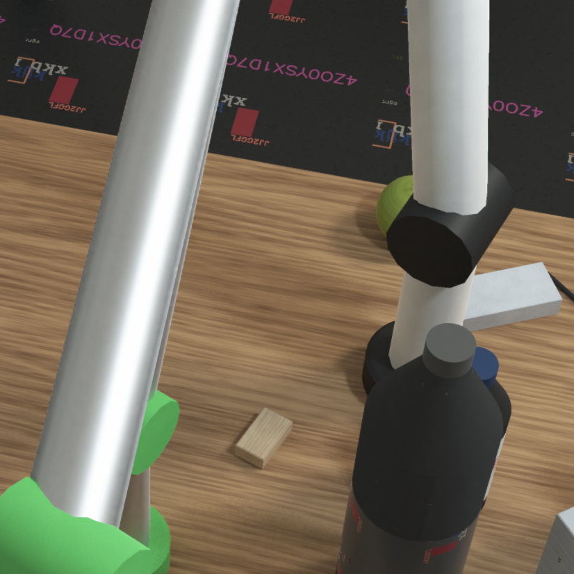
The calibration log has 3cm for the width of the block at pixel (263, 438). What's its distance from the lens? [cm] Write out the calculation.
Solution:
True span ≈ 3.0 cm, as given
Edges: (249, 427), (277, 448)
Span in the image = √((277 - 249)² + (448 - 427)²) = 35 px
Focal length ≈ 1640 px
Depth = focal length · true span / span in the image = 1640 · 3.0 / 35 = 140.6 cm
